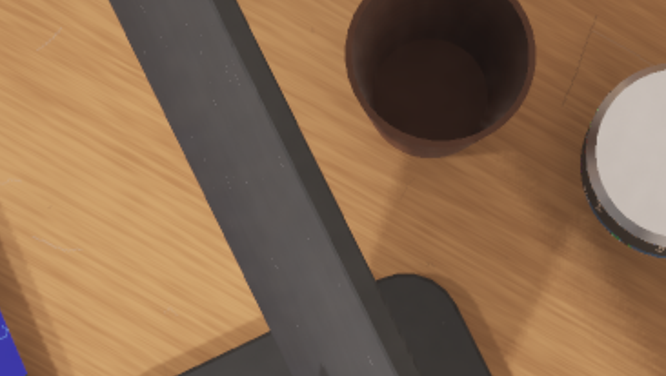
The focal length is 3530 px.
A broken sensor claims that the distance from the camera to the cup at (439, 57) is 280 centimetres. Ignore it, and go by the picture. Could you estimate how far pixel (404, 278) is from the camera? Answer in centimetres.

Approx. 158.5 centimetres

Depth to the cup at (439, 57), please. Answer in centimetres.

Approx. 161.1 centimetres

